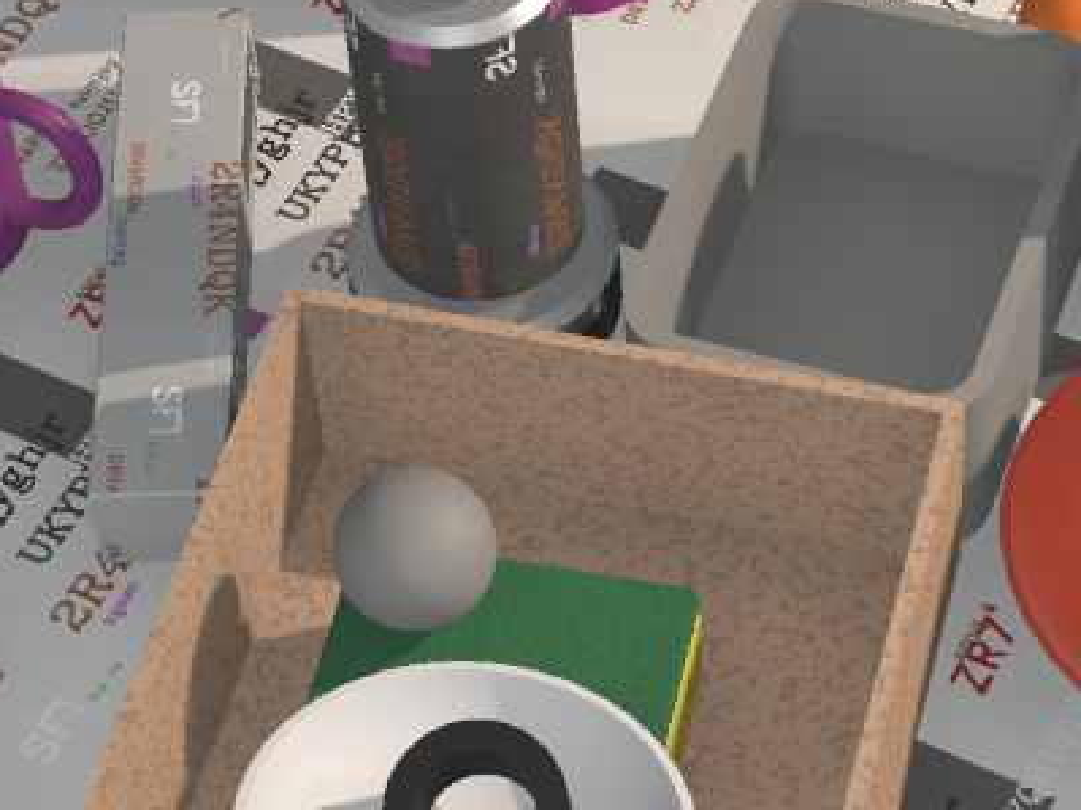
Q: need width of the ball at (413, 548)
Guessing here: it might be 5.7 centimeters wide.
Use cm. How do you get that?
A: Distance ≈ 107.1 cm
Endpoints: (334, 548), (494, 548)
Size in the image = 494 − 334 = 160 px
Focal length ≈ 3860 px
Actual size = distance × size in the image / focal length = 107.1 × 160 / 3860 = 4.4 cm
